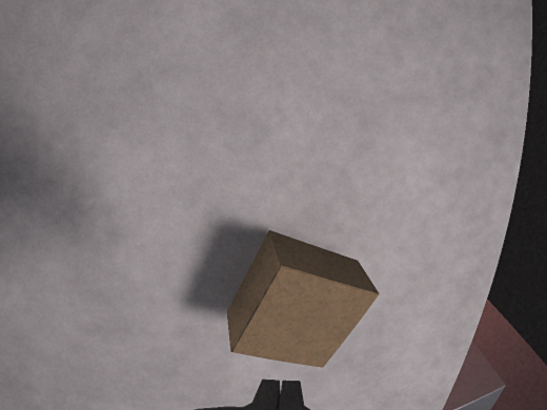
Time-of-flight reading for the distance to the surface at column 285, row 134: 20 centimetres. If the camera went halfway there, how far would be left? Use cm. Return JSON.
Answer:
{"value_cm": 10}
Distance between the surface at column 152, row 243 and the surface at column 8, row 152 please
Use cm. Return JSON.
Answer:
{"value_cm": 11.4}
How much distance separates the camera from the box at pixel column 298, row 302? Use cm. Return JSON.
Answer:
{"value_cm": 20.2}
